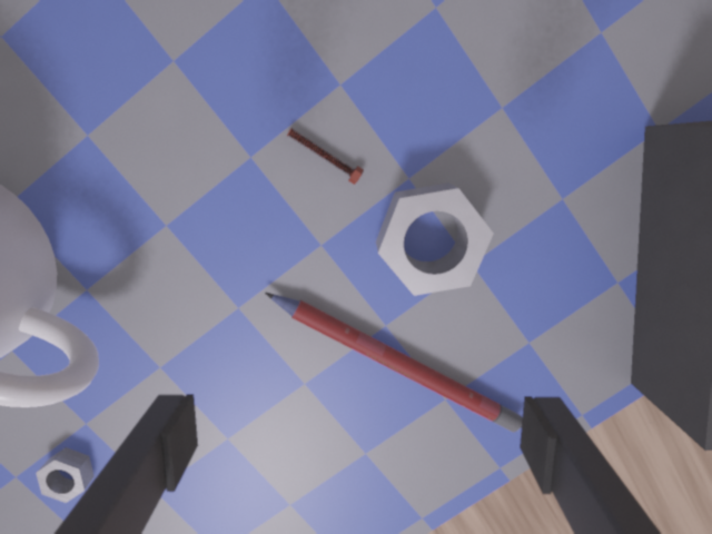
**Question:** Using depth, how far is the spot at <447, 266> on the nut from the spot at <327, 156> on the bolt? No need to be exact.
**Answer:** 6 centimetres.

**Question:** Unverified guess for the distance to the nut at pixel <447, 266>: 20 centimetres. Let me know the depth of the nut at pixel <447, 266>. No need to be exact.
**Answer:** 21 centimetres.

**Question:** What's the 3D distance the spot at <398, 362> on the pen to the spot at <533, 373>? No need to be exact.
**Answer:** 6 centimetres.

